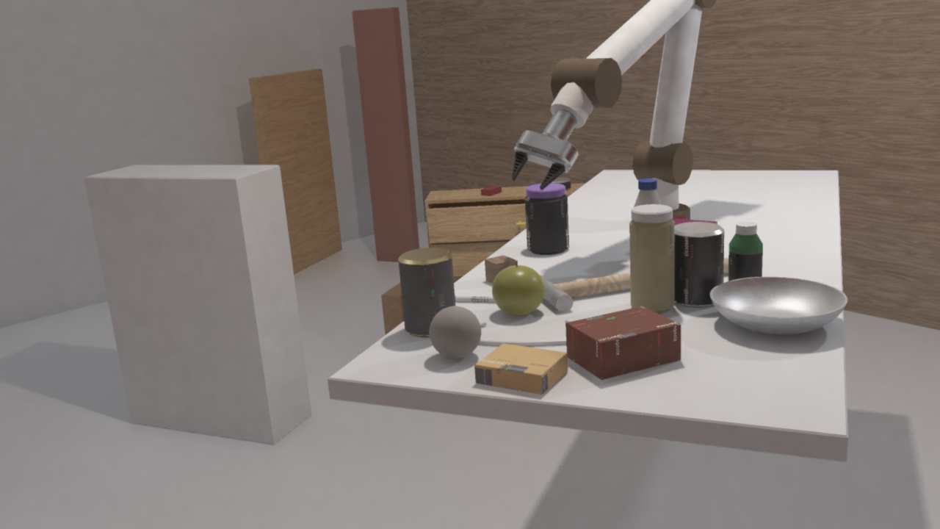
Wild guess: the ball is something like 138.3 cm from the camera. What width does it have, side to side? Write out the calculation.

Depth: about 106.0 cm
Edge pixels: (437, 350), (473, 314)
Size in the image = sqrt((473 - 437)^2 + (350 - 314)^2) = 51 px
Focal length: about 850 px
True size = depth * size in the image / focal length = 106.0 * 51 / 850 = 6.4 cm
